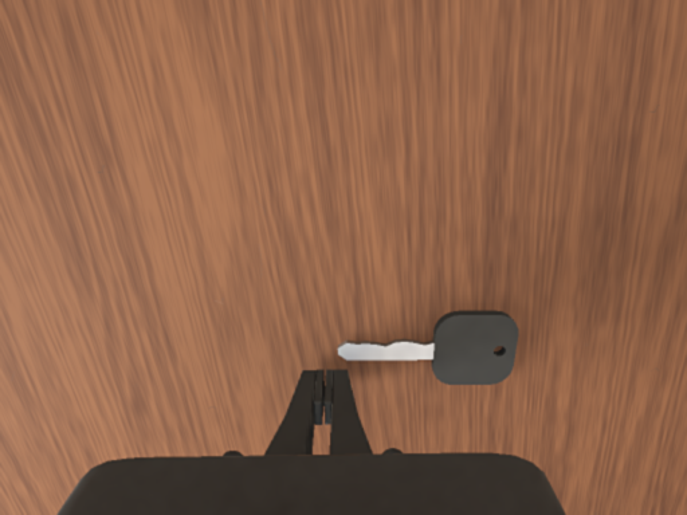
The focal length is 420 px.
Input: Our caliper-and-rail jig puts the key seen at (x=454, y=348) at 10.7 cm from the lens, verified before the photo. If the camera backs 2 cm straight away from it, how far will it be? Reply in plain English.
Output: That comes to 12.7 cm.
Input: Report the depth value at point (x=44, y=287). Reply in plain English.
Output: It's 10.4 cm away.
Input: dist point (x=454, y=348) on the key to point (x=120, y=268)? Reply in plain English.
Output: It comes to 8.5 cm.
